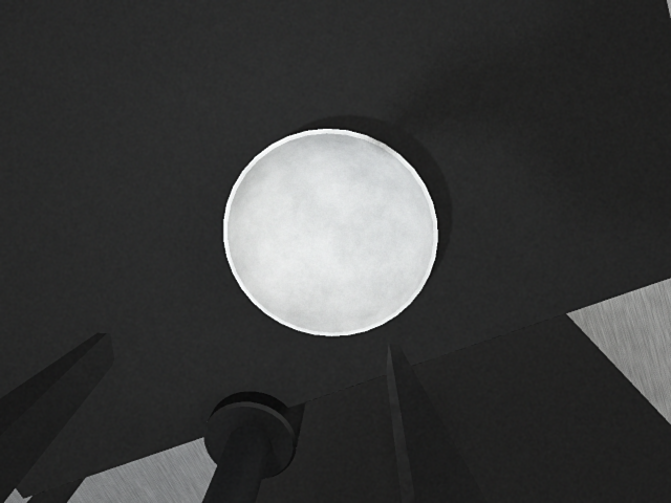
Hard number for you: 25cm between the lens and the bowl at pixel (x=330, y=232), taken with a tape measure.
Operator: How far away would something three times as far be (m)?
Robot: 0.75
